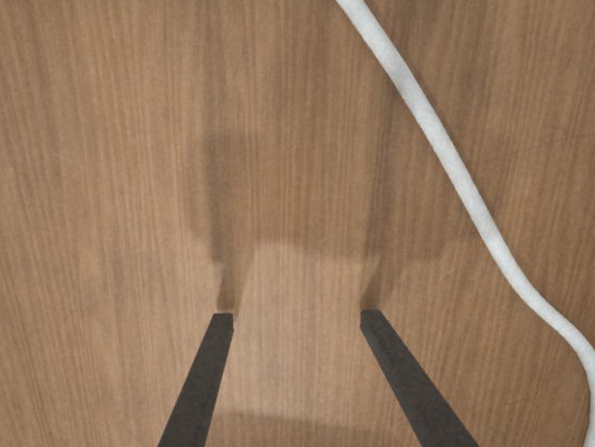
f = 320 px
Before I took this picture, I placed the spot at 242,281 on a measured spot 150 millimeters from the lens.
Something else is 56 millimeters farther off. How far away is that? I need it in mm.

206 millimeters

